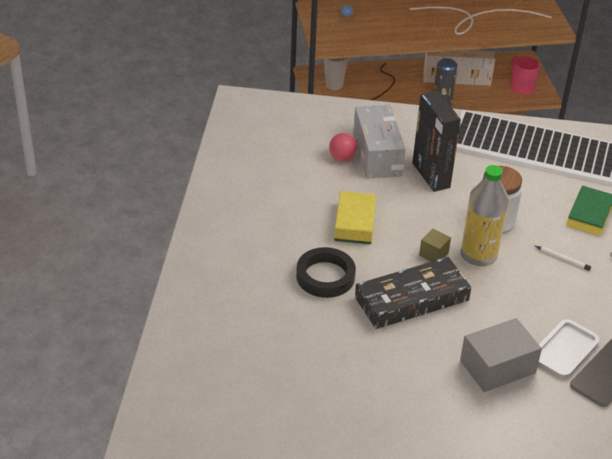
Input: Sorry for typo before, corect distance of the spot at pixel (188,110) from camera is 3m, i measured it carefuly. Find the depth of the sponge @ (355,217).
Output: 1.73m.
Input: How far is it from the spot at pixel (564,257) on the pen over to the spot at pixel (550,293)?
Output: 0.07m
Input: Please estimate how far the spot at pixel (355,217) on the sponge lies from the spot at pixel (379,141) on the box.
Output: I get 0.15m.
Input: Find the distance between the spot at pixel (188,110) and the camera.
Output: The depth is 3m.
